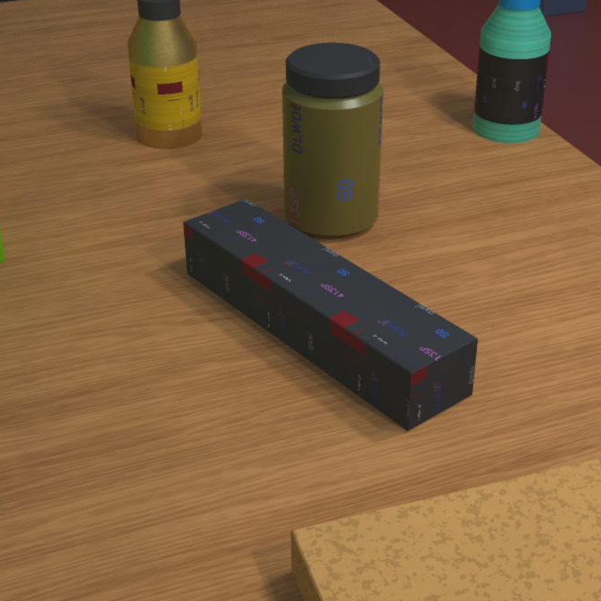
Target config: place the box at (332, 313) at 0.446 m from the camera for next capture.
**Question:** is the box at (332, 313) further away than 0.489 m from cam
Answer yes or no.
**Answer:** Yes.

